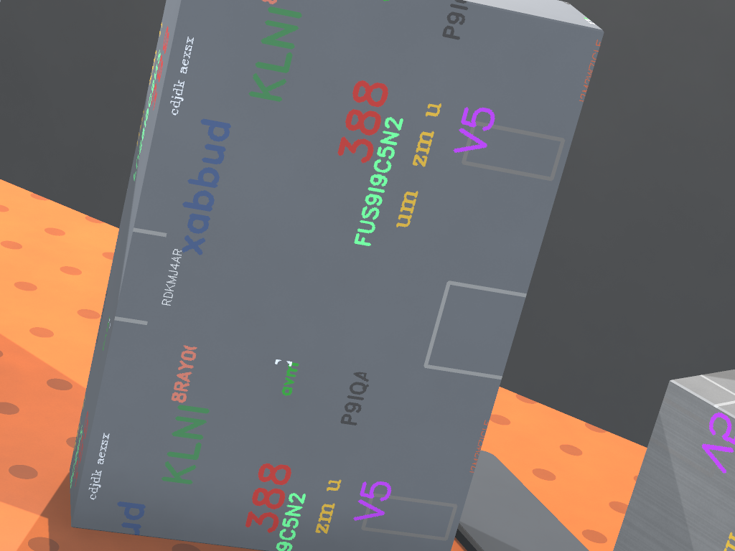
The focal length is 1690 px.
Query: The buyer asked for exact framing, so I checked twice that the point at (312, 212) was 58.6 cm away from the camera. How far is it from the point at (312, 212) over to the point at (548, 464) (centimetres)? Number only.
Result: 23.6
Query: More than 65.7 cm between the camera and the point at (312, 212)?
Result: No.
